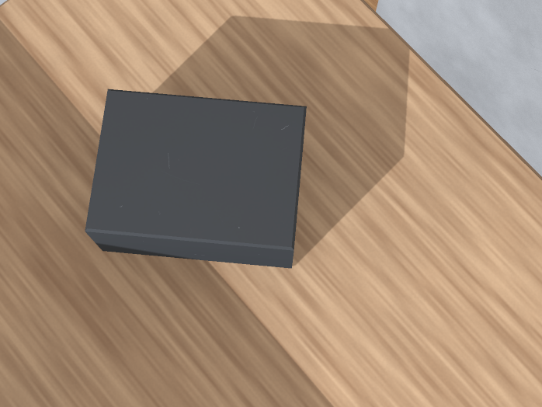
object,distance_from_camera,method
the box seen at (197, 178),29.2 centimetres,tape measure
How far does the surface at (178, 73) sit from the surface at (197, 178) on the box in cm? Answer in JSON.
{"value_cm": 6.6}
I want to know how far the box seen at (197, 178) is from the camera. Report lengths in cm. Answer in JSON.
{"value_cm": 29.2}
